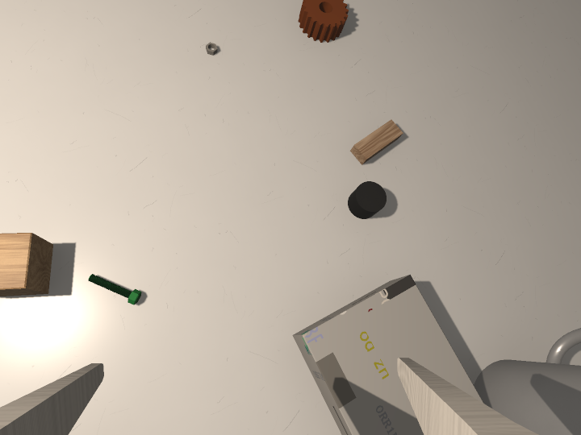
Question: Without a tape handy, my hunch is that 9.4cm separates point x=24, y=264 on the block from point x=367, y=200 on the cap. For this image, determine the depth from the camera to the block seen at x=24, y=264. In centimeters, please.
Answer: 25.2cm

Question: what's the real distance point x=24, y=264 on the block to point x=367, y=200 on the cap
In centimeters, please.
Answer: 25.5cm

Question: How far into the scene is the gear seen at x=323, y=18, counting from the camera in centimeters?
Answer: 37.6cm

